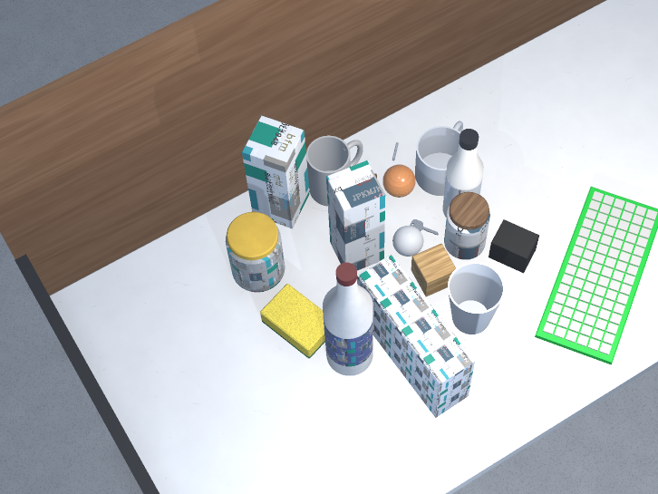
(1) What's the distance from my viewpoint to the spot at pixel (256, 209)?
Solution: 214 cm, roughly.
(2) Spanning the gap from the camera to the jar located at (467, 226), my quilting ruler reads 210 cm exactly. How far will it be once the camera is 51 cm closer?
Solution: Going by the figure you gave, it's 159 cm.
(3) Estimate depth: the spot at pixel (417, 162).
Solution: The camera is 223 cm from the spot at pixel (417, 162).
